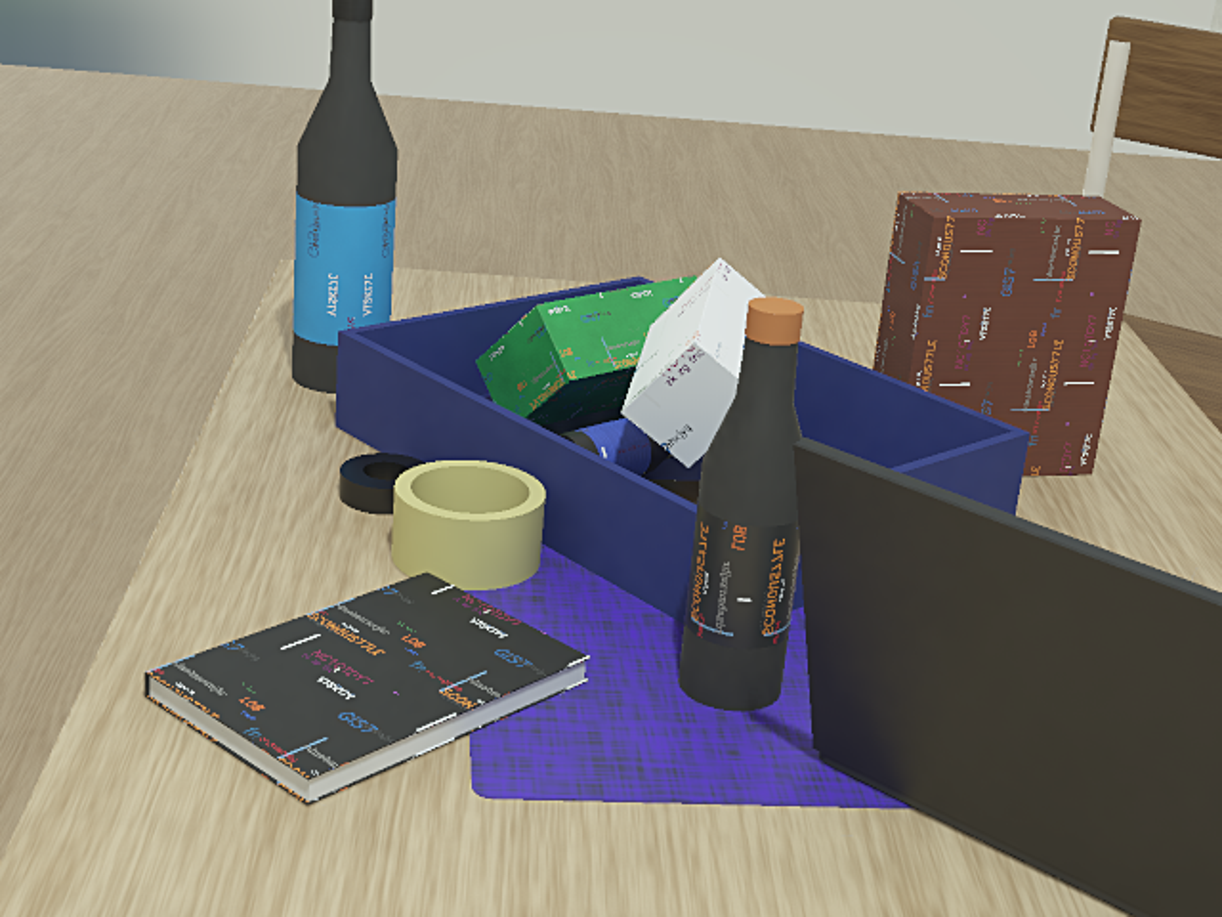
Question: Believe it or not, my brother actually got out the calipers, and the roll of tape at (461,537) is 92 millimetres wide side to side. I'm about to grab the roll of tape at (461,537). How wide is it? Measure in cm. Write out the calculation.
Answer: Actual span: about 9.2 cm (as stated)
No estimate is needed, so the answer is 9.2 cm.
